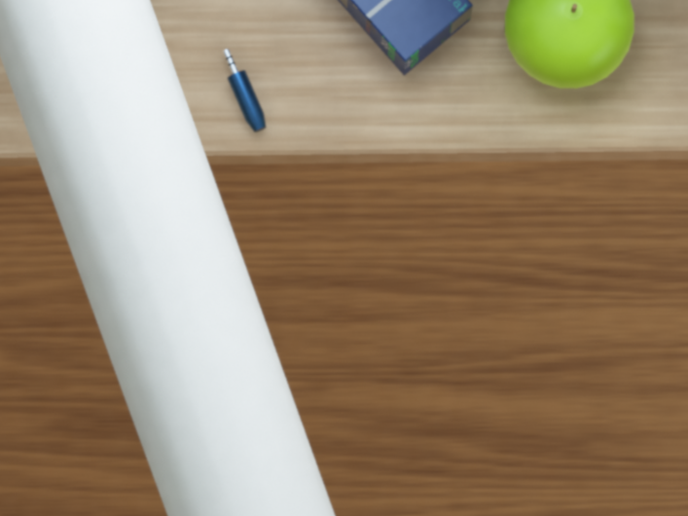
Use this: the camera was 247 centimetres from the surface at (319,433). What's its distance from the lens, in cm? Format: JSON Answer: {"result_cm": 247}
